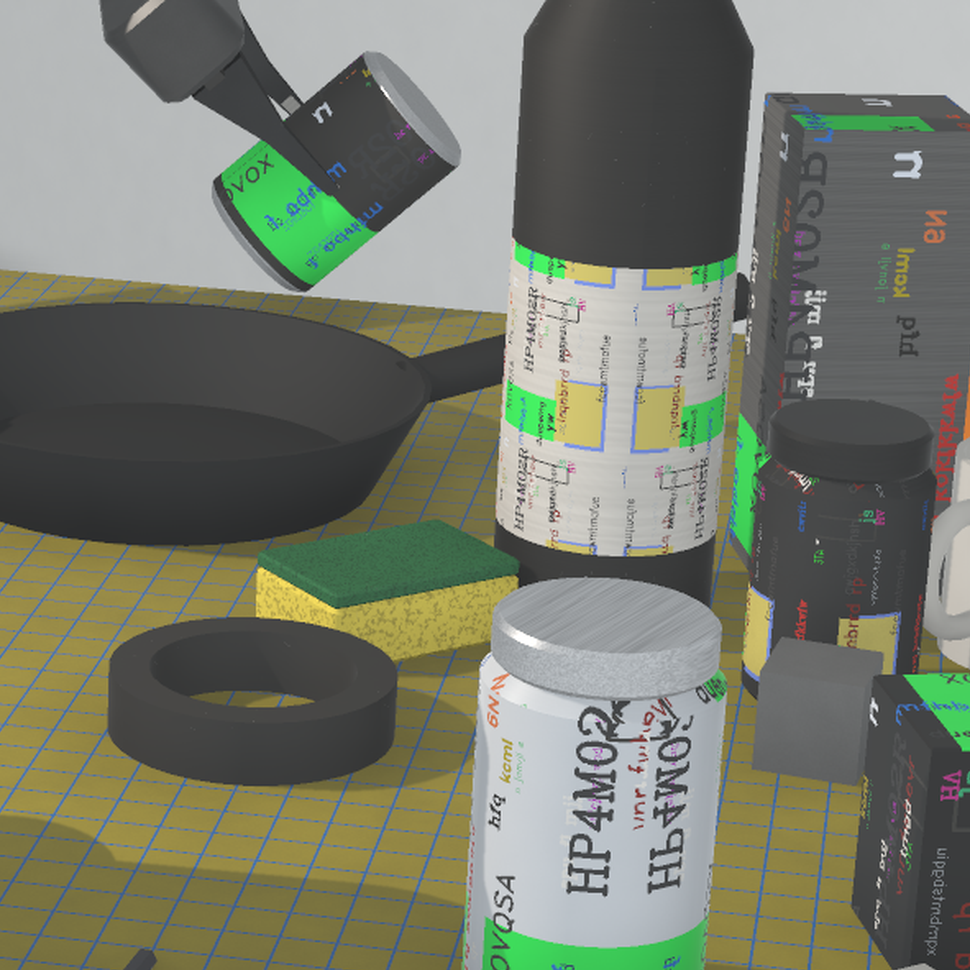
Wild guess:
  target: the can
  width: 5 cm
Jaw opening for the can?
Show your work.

Depth ≈ 181.8 cm
Opposite edges: (288, 117), (382, 229)
Size in pixels = √((382 − 288)² + (229 − 117)²) = 146 px
Focal length ≈ 3630 px
Actual size = depth × size in pixels / focal length = 181.8 × 146 / 3630 = 7.3 cm
